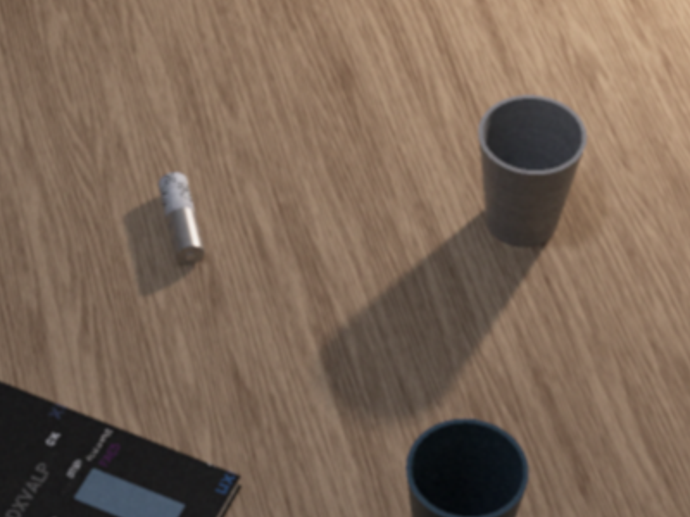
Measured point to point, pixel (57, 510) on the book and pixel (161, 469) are 0.07 meters apart.
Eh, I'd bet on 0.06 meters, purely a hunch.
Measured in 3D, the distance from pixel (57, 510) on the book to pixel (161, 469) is 0.07 meters.
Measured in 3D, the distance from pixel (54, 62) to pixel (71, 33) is 0.03 meters.
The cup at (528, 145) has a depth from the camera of 1.36 meters.
